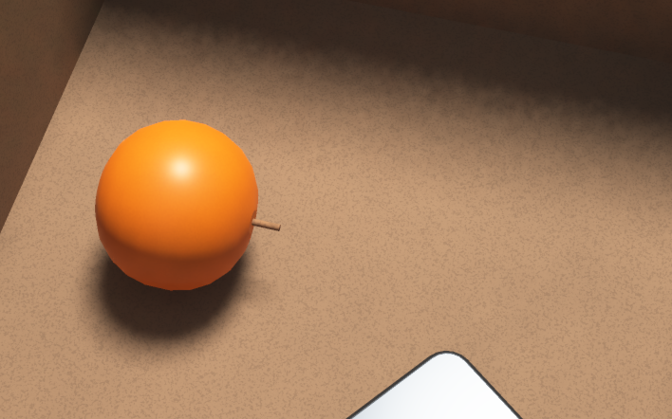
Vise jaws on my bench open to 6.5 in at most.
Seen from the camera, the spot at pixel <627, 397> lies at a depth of 20 in.
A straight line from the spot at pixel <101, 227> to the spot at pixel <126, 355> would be 2 in long.
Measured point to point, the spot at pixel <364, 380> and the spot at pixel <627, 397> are 3.7 in apart.
